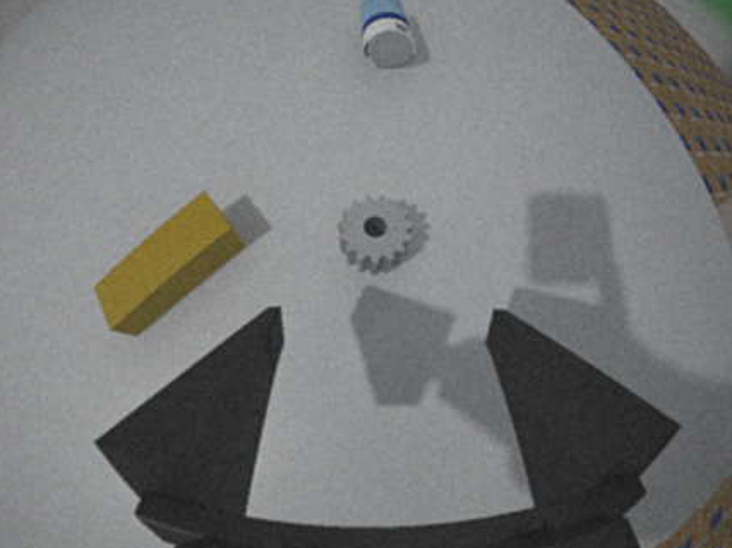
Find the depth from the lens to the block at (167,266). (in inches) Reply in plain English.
The z-distance from the camera to the block at (167,266) is 5in.

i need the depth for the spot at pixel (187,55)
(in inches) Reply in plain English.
Seen from the camera, the spot at pixel (187,55) lies at a depth of 7.9in.

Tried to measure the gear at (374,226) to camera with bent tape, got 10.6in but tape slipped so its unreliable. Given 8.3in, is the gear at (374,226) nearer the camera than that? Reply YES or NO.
YES

